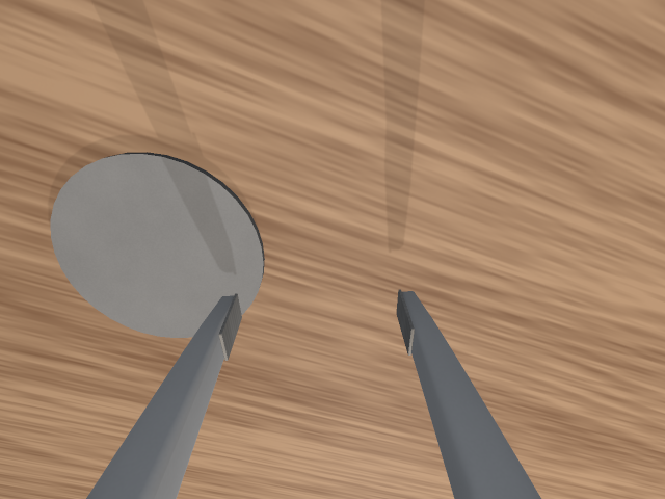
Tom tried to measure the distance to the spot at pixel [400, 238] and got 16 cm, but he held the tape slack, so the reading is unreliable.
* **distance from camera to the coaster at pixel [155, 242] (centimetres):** 14.7
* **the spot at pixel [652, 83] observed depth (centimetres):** 12.7
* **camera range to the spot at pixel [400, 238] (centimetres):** 15.3
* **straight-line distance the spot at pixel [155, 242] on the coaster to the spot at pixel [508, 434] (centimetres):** 23.8
